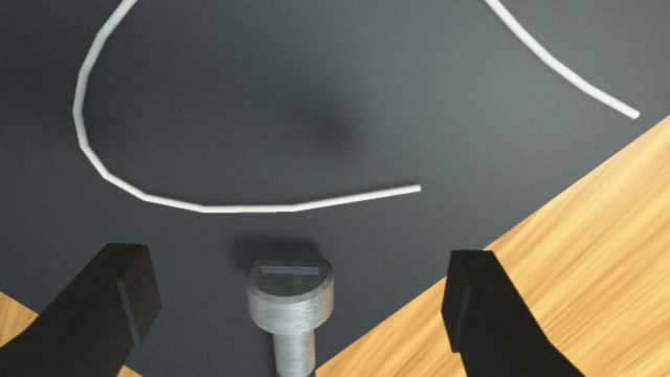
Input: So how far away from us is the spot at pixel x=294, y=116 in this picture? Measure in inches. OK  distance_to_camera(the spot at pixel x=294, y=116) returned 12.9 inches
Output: 12.9 inches
